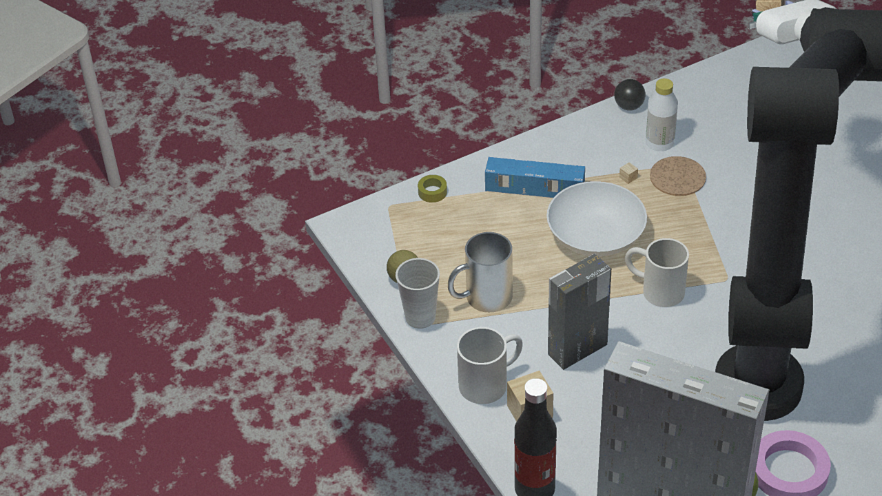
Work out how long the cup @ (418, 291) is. around 0.11 m
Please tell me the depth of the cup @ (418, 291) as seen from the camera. around 2.6 m
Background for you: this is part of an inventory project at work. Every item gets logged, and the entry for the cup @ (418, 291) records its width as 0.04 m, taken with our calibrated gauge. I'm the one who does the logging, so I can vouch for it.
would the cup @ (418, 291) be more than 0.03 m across yes
